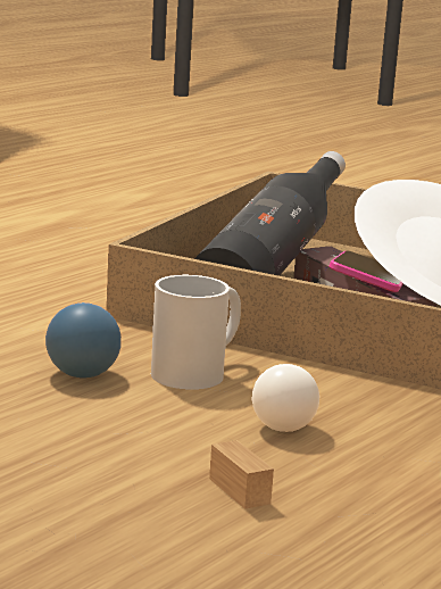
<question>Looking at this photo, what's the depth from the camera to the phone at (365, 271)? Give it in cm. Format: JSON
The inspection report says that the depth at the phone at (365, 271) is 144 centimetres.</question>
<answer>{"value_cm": 144}</answer>
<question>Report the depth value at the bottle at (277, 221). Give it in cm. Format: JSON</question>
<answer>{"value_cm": 152}</answer>
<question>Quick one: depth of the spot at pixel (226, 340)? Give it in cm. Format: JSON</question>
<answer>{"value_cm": 136}</answer>
